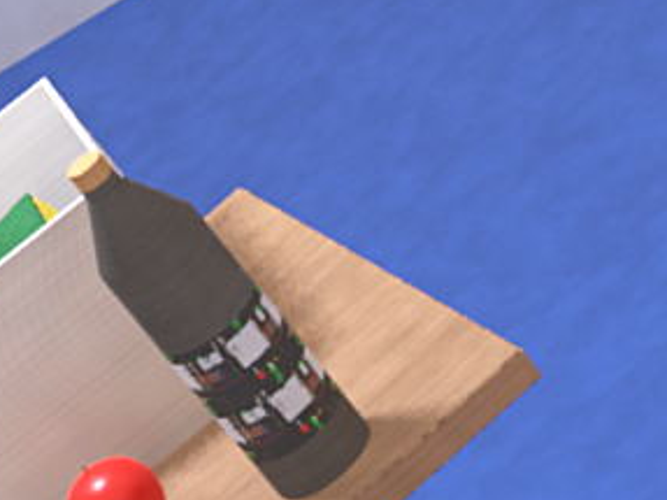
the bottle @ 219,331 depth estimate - 3 meters.
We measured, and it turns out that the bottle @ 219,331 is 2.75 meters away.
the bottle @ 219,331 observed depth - 2.75 meters.
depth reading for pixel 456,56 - 5.23 meters.
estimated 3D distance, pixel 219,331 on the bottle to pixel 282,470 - 0.12 meters.
